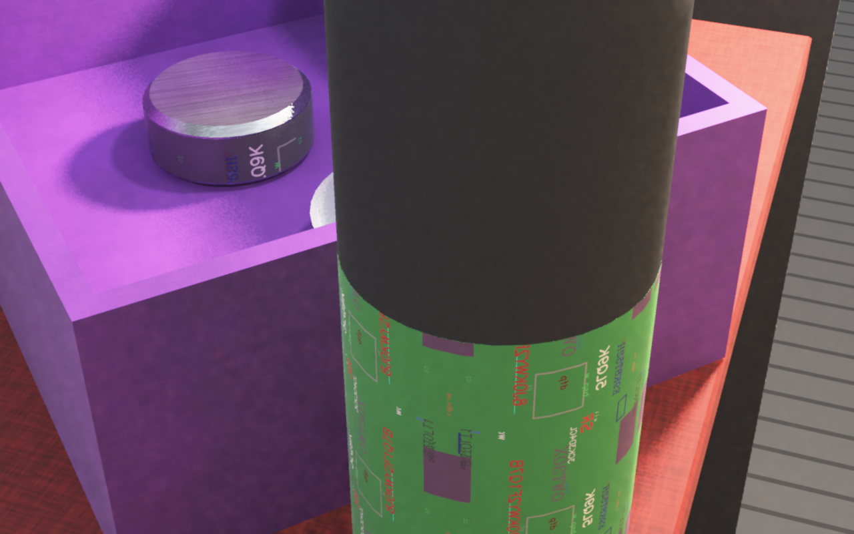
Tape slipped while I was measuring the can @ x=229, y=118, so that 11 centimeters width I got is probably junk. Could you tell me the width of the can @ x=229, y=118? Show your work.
Depth ≈ 66.3 cm
Opposite edges: (145, 127), (312, 110)
Size in pixels = √((312 − 145)² + (127 − 110)²) = 168 px
Focal length ≈ 1330 px
Actual size = depth × size in pixels ÷ focal length = 66.3 × 168 ÷ 1330 = 8.4 cm
